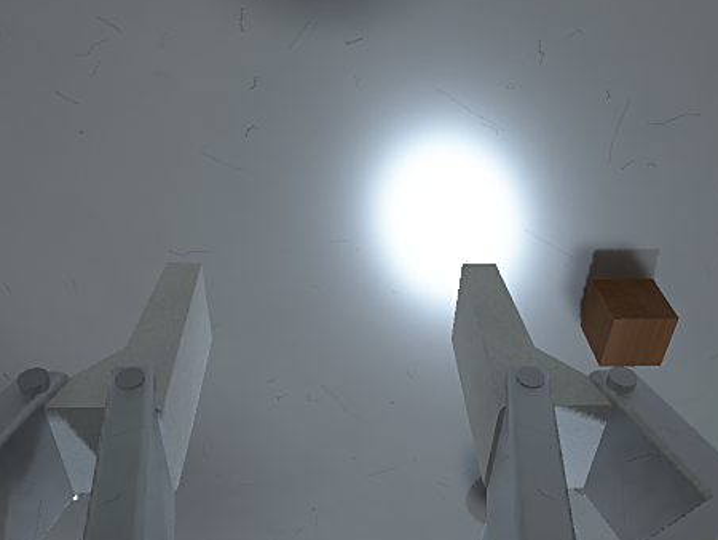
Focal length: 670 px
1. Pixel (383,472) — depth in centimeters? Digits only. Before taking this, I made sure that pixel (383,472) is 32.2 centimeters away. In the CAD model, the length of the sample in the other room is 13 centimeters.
32.2
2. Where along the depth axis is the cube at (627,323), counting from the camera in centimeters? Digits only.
24.1
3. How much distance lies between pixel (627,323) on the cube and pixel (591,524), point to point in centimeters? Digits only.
16.5
